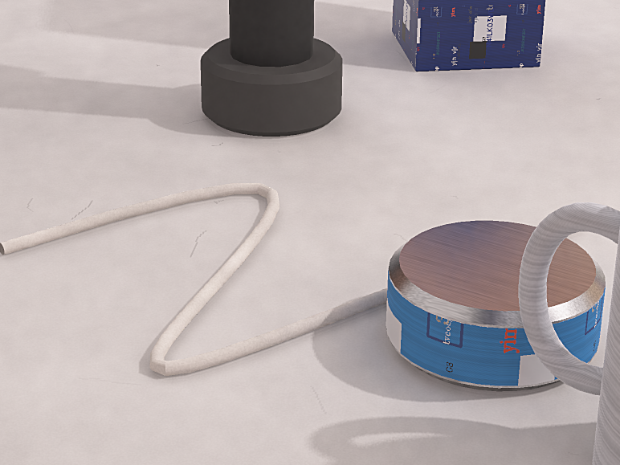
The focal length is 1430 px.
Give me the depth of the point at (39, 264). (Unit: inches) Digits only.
25
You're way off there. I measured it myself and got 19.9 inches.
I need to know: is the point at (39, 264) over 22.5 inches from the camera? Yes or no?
no
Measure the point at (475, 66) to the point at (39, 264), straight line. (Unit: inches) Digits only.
10.6
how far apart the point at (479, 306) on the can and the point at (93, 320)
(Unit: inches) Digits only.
5.1
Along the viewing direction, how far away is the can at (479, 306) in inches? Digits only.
16.7
